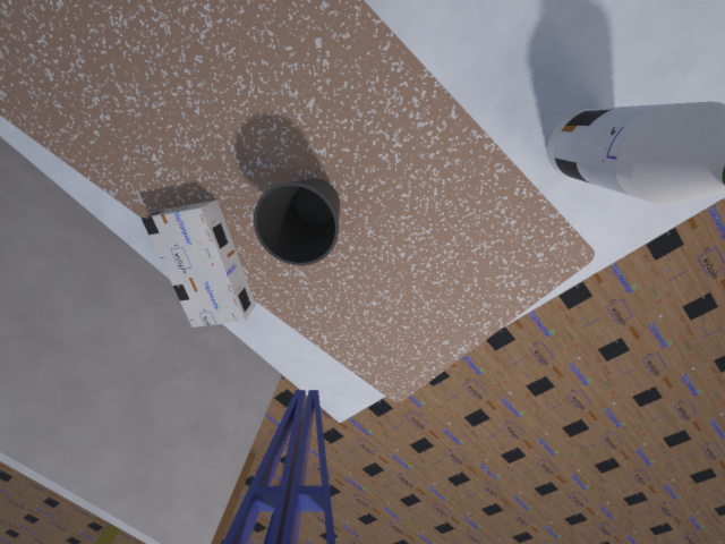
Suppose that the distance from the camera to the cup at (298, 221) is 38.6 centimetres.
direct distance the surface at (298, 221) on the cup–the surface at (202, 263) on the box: 12.7 centimetres
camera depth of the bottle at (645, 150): 21.9 centimetres
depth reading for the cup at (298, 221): 38.6 centimetres
